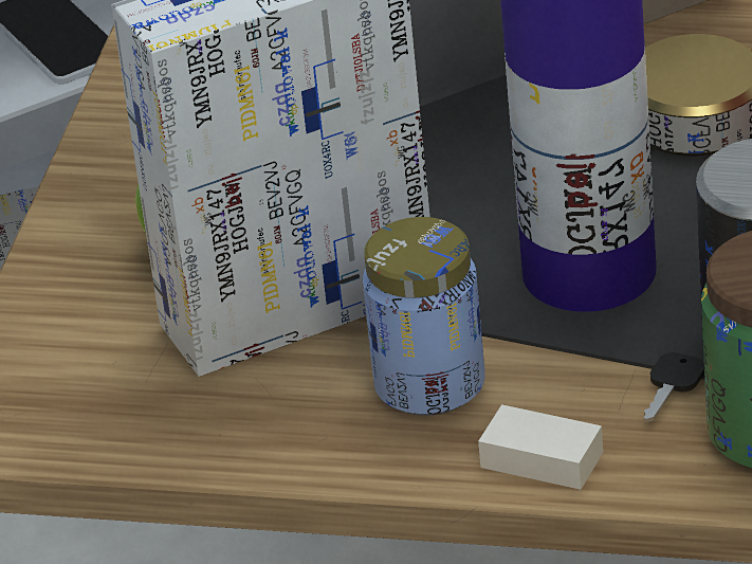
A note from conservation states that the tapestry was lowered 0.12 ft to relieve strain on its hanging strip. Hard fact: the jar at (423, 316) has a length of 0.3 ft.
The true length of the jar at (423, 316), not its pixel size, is 0.3 ft.
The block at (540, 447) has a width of 0.1 ft.
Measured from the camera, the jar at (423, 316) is 5.6 ft away.
